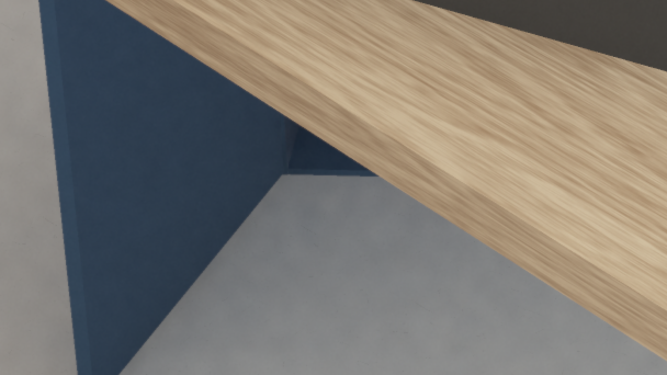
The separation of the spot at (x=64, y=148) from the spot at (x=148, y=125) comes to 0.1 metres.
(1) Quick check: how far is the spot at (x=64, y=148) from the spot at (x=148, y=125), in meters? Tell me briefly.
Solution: According to the information above, 0.1 metres.
